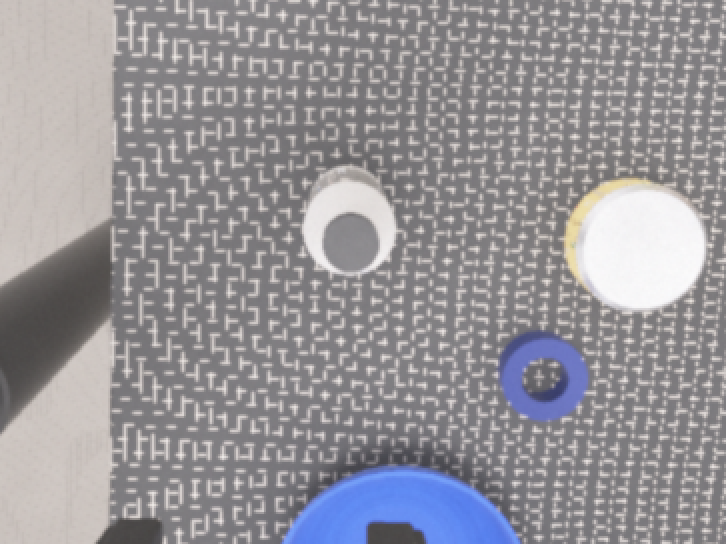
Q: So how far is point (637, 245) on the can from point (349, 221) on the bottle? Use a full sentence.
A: Measured point to point, point (637, 245) on the can and point (349, 221) on the bottle are 0.215 m apart.
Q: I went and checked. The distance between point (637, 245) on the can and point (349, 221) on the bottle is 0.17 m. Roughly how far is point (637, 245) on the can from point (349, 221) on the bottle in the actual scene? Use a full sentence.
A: As the crow flies, point (637, 245) on the can to point (349, 221) on the bottle is 0.17 m.
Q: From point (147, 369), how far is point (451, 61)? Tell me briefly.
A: Going straight from point (147, 369) to point (451, 61) covers 0.236 m.
